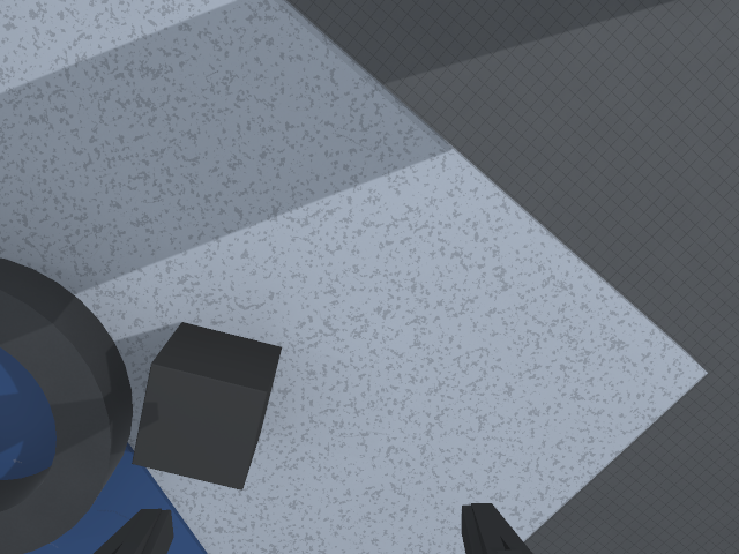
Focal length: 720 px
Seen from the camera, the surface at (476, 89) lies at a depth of 934 millimeters.
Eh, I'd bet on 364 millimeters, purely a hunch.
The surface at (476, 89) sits 934 millimeters from the camera.
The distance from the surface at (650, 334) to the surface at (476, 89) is 717 millimeters.
